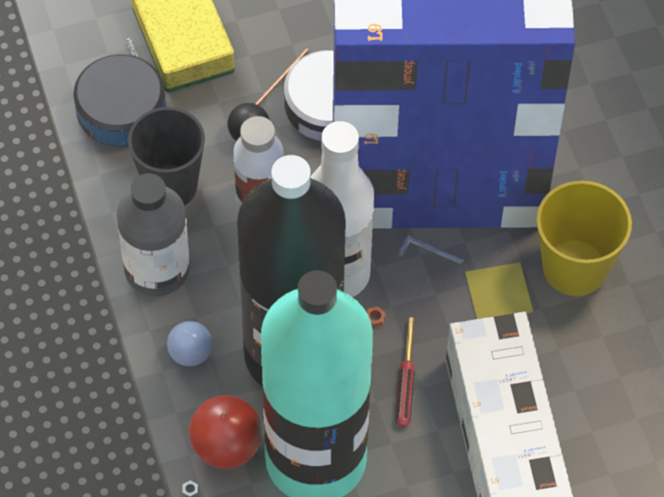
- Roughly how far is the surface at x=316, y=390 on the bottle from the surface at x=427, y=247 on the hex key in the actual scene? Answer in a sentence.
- I get 0.35 m.
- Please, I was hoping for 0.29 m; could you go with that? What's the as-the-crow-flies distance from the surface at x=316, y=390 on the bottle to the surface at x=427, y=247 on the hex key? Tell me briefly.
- roughly 0.35 m
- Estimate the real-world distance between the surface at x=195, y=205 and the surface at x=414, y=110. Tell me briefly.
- 0.28 m
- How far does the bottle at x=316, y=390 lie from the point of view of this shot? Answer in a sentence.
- The camera is 1.89 m from the bottle at x=316, y=390.
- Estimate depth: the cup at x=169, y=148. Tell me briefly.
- Close to 2.23 m.
